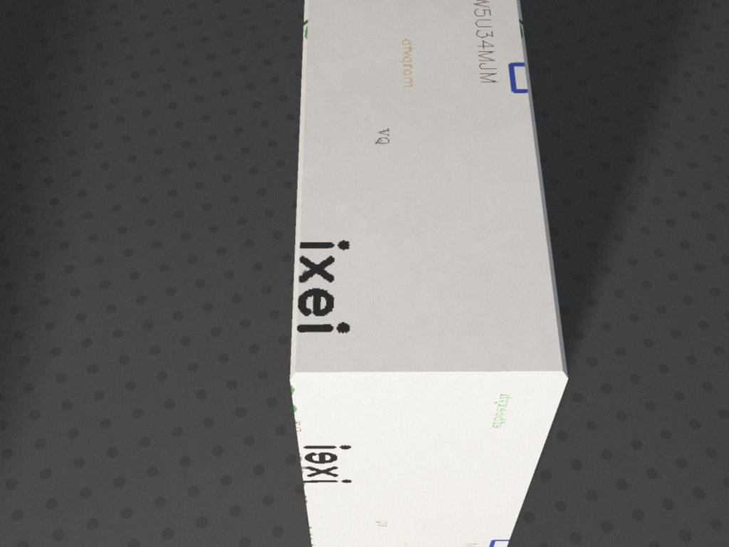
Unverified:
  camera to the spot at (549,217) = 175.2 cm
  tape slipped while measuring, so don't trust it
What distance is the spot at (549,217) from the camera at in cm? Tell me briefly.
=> The z-distance from the camera to the spot at (549,217) is 37.4 cm.
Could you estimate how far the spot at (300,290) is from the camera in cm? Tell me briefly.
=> The z-distance from the camera to the spot at (300,290) is 15.8 cm.
